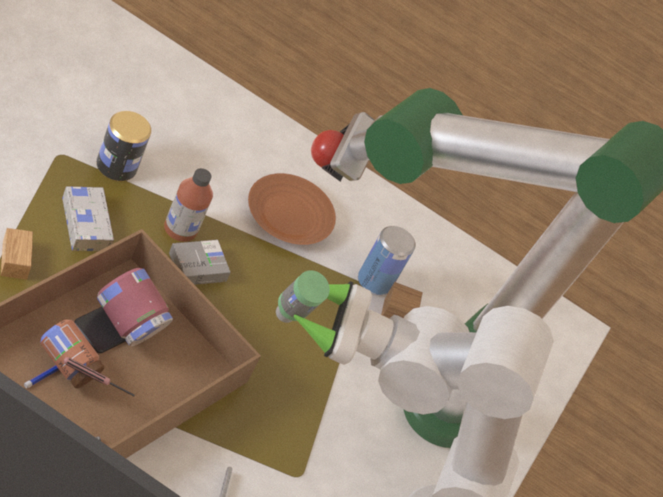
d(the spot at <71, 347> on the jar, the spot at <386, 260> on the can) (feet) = 2
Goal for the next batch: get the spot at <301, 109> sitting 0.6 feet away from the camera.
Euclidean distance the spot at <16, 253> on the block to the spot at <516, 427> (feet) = 2.8
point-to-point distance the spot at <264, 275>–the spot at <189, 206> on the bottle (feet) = 0.6
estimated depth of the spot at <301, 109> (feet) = 14.2
